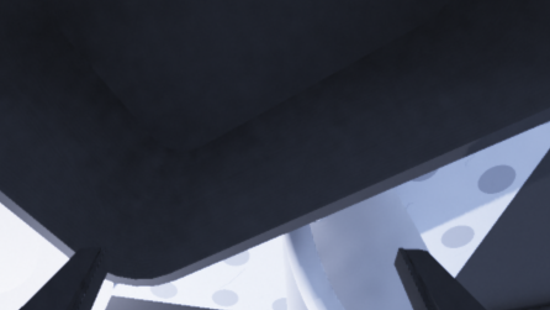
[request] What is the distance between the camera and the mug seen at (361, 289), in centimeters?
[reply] 13.5
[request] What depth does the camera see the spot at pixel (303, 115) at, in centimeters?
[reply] 14.7
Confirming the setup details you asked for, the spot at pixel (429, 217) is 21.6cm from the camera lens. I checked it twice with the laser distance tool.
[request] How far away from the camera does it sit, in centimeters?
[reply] 21.6
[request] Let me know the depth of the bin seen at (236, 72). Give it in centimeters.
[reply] 16.1
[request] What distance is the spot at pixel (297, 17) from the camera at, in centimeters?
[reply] 15.1
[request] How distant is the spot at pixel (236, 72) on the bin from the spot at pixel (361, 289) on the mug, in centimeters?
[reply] 10.4
